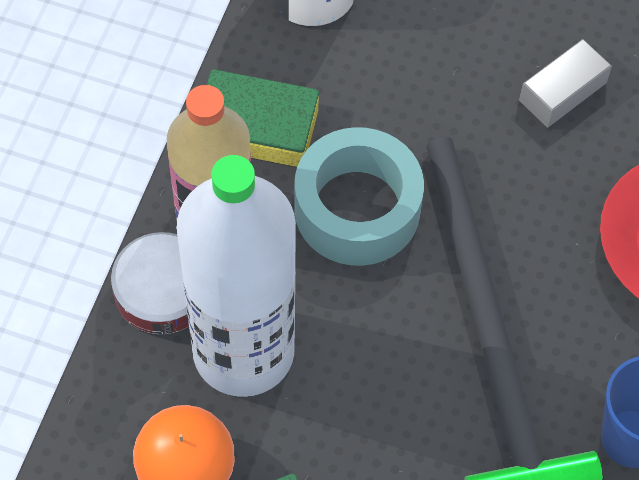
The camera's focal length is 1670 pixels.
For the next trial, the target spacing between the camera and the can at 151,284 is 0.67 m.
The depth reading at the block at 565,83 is 1.53 m.
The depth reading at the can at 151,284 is 1.43 m.
